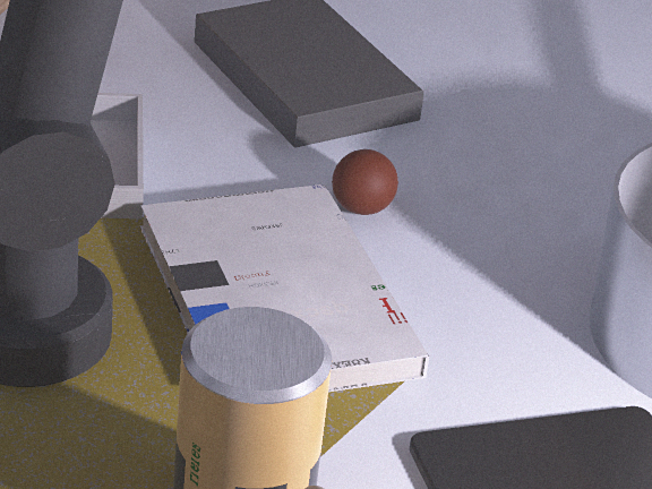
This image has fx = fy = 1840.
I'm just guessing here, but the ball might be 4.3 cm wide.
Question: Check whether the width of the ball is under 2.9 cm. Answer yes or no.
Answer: no

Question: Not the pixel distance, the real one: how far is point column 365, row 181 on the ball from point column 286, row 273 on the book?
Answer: 9.8 cm

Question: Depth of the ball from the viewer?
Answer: 117.1 cm

